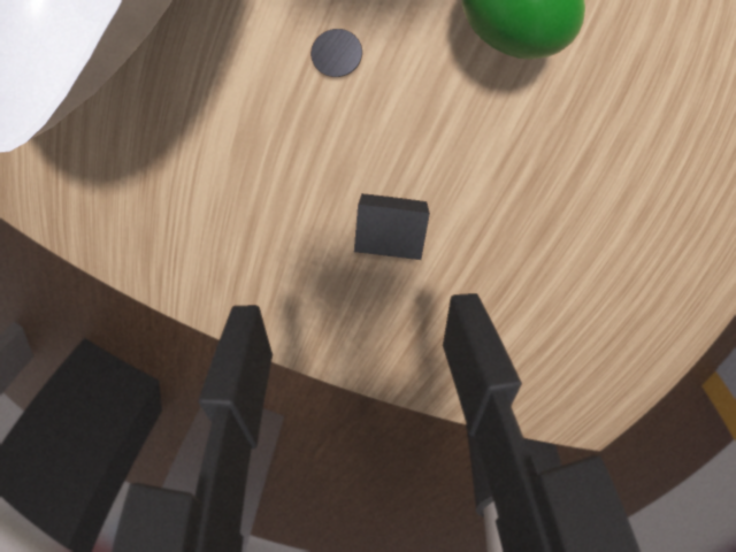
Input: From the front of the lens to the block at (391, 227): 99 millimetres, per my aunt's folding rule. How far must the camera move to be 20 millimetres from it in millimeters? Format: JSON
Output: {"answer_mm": 79}
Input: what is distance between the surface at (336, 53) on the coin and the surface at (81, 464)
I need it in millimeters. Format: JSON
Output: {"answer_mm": 1404}
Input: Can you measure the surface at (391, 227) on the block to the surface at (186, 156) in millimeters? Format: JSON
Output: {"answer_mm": 76}
